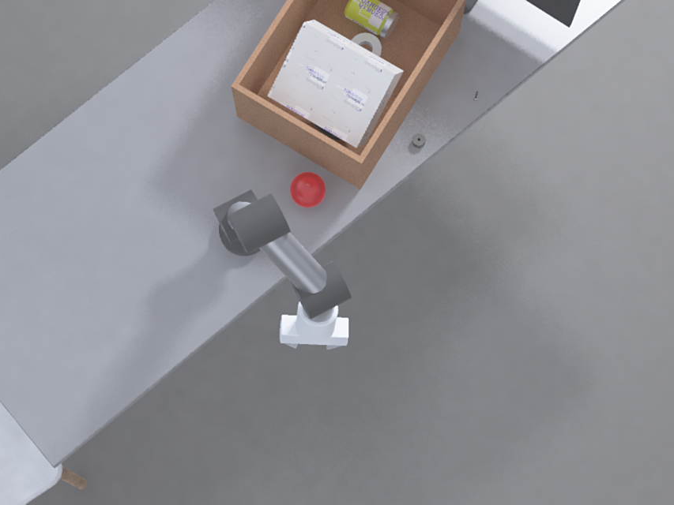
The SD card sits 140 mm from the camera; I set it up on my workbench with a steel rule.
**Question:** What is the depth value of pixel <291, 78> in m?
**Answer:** 3.65

